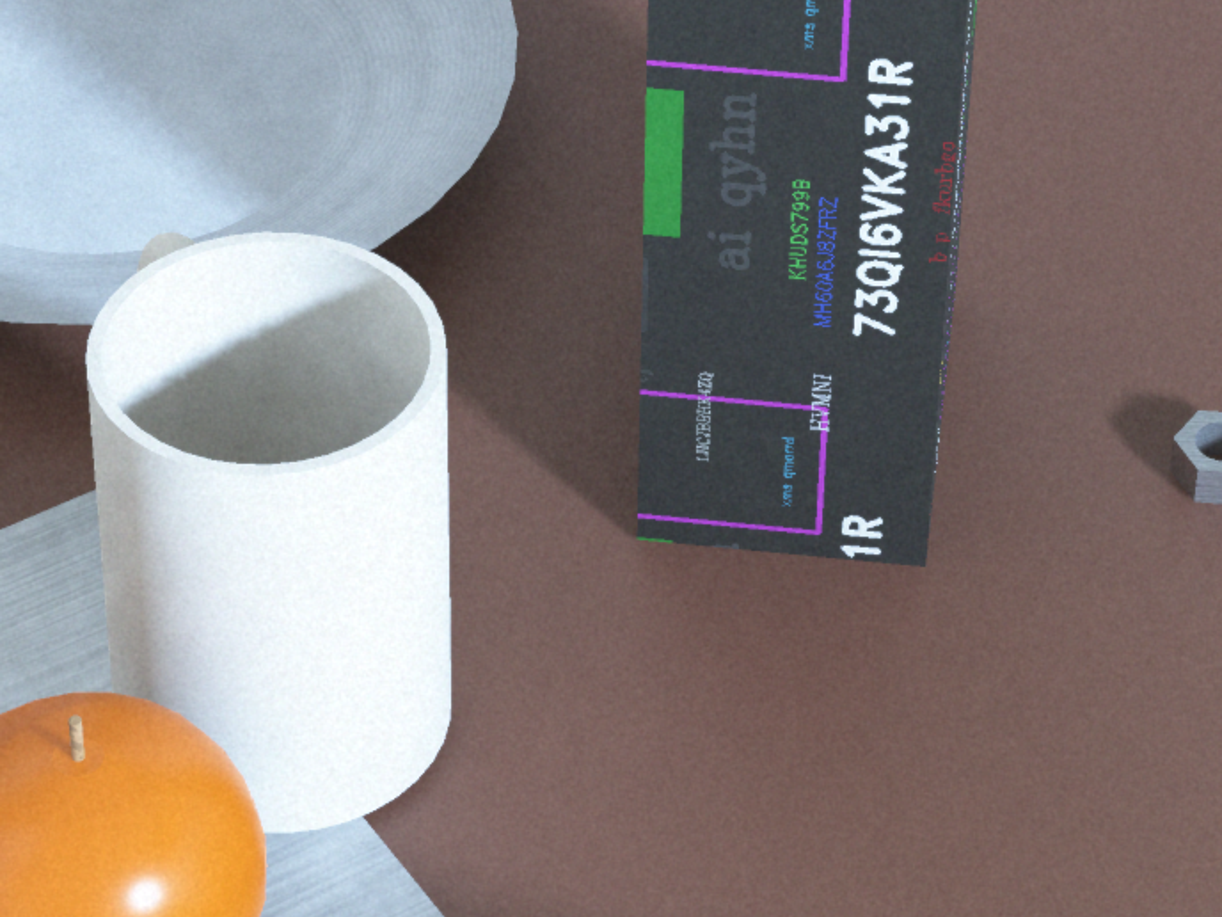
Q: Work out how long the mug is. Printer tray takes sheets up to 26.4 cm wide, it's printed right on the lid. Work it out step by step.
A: Depth ≈ 99.8 cm
Edge pixels: (264, 234), (273, 832)
Size in the image = sqrt((273 - 264)^2 + (832 - 234)^2) = 598 px
Focal length ≈ 4900 px
Actual size = depth * size in the image / focal length = 99.8 * 598 / 4900 = 12.2 cm
